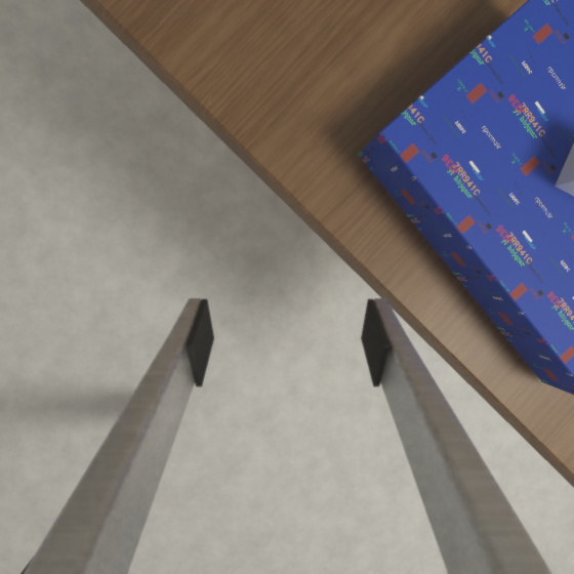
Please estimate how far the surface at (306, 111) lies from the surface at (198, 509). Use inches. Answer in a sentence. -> The vector from the surface at (306, 111) to the surface at (198, 509) has a length of 50.5 inches.
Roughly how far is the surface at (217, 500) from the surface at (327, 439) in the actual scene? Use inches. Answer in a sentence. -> The segment joining the surface at (217, 500) and the surface at (327, 439) has a length of 16.7 inches.
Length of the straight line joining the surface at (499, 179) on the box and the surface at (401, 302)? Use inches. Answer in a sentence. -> A string stretched from the surface at (499, 179) on the box to the surface at (401, 302) would measure 3.8 inches.
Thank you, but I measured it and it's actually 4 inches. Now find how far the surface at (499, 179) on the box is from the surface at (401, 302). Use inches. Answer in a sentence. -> Taking depth into account, the surface at (499, 179) on the box and the surface at (401, 302) are 4 inches apart.
